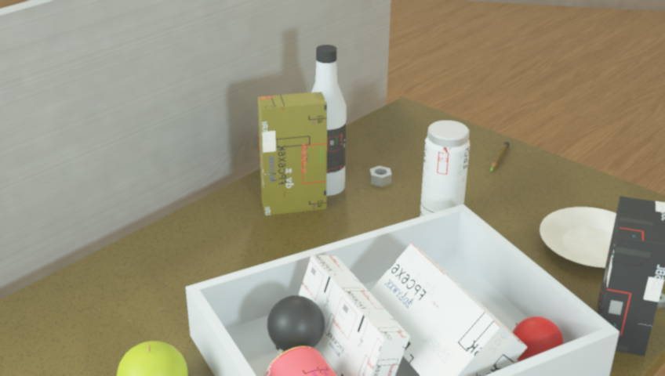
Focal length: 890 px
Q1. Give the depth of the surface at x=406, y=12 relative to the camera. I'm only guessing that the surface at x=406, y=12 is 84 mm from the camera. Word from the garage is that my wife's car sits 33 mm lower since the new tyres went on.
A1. 3963 mm.

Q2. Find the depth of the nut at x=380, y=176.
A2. 1399 mm.

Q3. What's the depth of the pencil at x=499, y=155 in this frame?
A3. 1476 mm.

